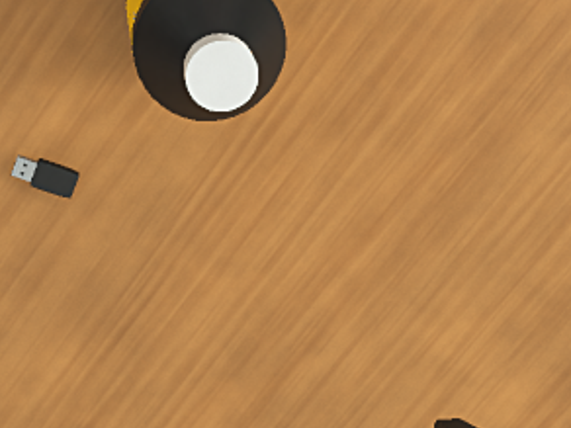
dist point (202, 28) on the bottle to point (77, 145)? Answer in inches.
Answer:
The 3D distance between point (202, 28) on the bottle and point (77, 145) comes to 7.3 inches.
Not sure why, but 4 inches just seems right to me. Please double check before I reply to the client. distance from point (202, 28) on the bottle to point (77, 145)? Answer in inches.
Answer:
Straight-line distance, point (202, 28) on the bottle to point (77, 145): 7.3 inches.
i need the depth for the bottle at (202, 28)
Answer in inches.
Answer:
Relative to the camera, the bottle at (202, 28) sits at a depth of 18.9 inches.
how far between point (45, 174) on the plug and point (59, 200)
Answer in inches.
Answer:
A straight line from point (45, 174) on the plug to point (59, 200) would be 0.8 inches long.
